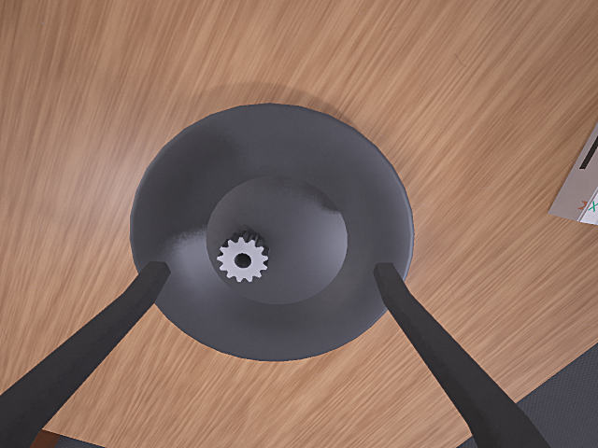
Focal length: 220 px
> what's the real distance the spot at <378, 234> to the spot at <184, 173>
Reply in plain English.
The direct distance between the spot at <378, 234> and the spot at <184, 173> works out to 13.1 cm.
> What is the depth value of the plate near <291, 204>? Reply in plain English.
The range from the camera to the plate near <291, 204> is 15.3 cm.
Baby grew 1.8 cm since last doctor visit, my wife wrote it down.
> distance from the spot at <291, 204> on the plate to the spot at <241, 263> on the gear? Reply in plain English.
The straight-line distance between the spot at <291, 204> on the plate and the spot at <241, 263> on the gear is 5.5 cm.
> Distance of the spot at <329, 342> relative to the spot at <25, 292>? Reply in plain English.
The straight-line distance between the spot at <25, 292> and the spot at <329, 342> is 24 cm.
